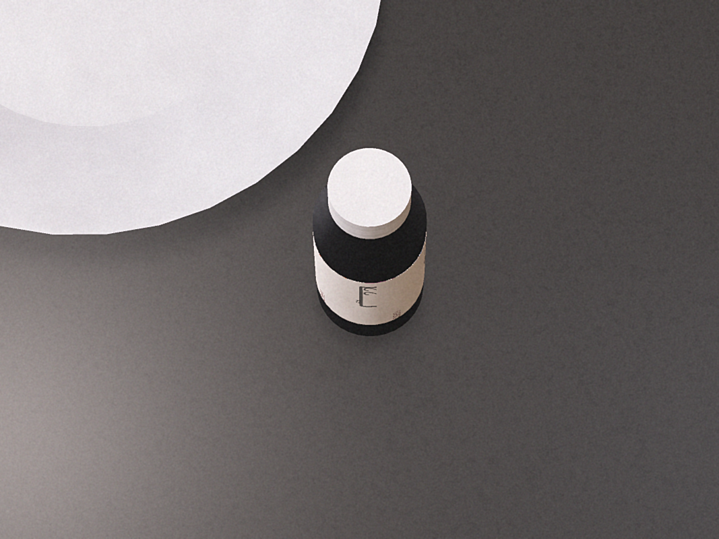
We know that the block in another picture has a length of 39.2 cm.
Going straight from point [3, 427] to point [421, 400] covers 16.3 cm.
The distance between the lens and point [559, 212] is 104.7 cm.
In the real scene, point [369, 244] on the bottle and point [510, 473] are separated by 12.3 cm, point to point.
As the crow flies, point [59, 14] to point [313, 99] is 11.3 cm.
